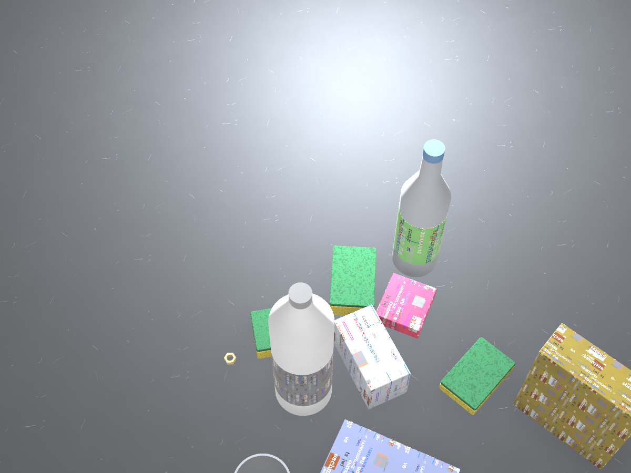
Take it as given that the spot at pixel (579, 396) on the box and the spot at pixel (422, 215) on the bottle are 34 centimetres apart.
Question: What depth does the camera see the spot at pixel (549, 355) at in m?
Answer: 1.21

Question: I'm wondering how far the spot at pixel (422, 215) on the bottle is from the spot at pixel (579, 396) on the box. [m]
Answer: 0.34

